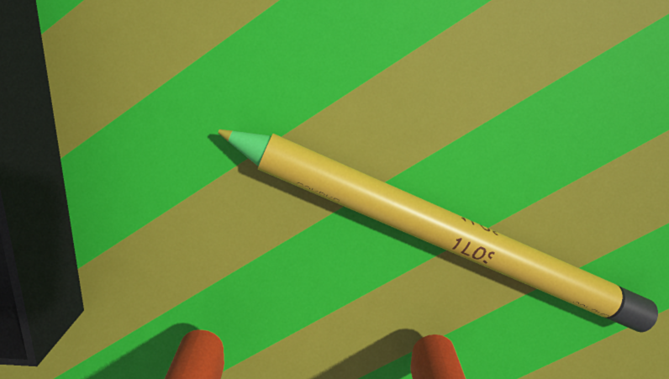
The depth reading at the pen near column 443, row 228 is 12.9 cm.
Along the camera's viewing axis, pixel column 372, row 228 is 14.1 cm out.
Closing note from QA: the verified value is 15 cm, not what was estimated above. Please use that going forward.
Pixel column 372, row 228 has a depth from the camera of 15 cm.
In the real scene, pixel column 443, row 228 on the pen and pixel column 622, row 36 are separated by 7 cm, point to point.
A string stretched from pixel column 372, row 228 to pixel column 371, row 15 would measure 6.2 cm.
